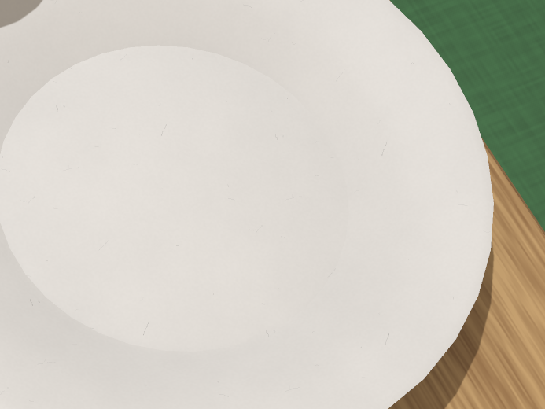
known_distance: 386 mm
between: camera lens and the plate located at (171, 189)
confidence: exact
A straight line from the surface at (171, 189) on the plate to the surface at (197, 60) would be 38 mm long.
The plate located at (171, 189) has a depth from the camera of 386 mm.
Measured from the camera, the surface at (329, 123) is 403 mm away.
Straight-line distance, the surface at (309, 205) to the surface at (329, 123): 24 mm.
